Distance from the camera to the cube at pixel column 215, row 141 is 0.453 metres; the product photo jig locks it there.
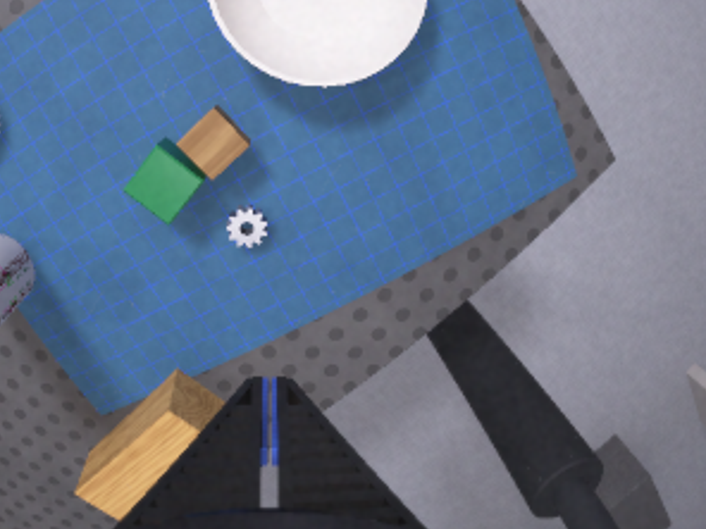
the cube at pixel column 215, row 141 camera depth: 0.453 metres.
